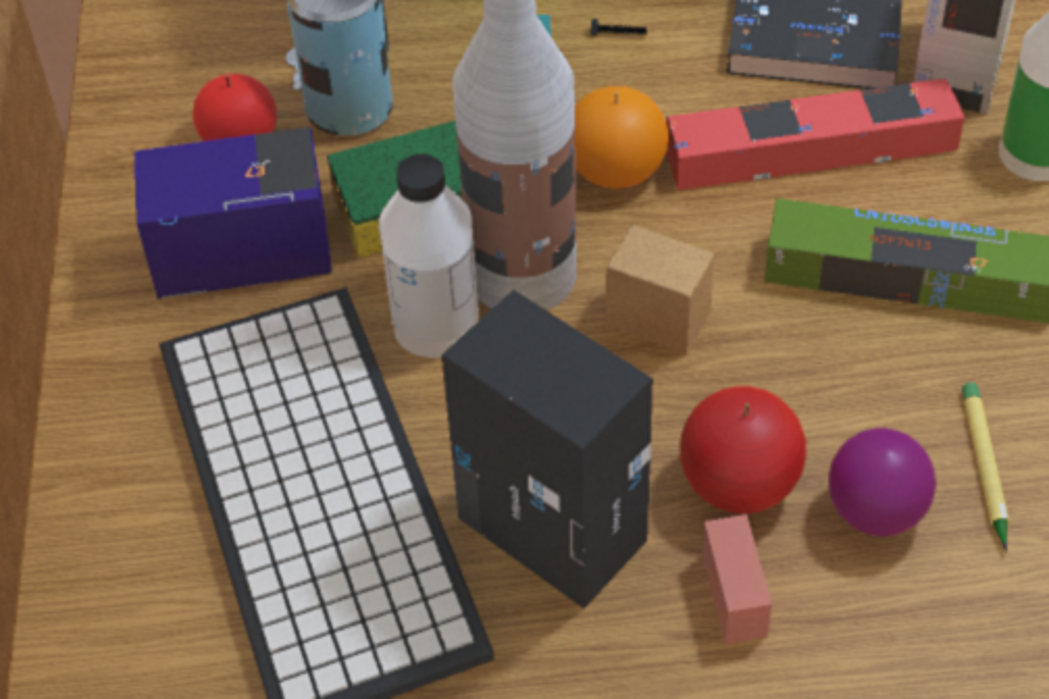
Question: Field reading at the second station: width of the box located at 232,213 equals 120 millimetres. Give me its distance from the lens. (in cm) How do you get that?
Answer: Real span ≈ 12.0 cm, as given
Edges: (139, 226), (322, 200)
Span in pixels = sqrt((322 - 139)^2 + (226 - 200)^2) = 185 px
Focal length ≈ 1820 px
Distance = focal length * real span / span in pixels = 1820 * 12.0 / 185 = 118.1 cm
